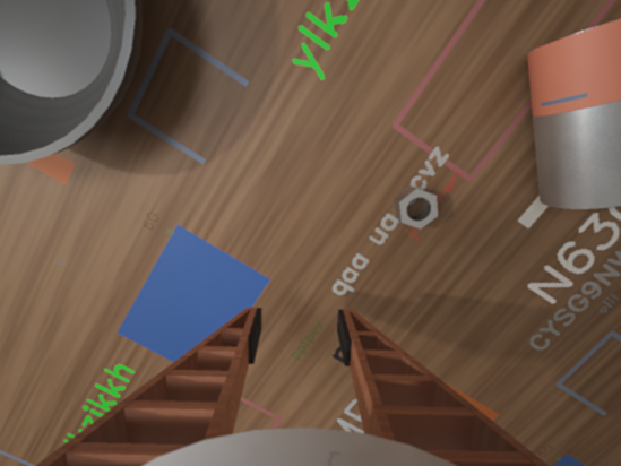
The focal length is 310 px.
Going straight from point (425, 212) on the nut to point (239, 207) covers 8.6 centimetres.
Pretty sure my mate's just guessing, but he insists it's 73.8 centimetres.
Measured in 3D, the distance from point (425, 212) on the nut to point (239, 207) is 8.6 centimetres.
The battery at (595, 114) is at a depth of 10.7 centimetres.
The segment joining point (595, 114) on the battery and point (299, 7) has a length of 11.3 centimetres.
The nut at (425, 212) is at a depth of 14.2 centimetres.
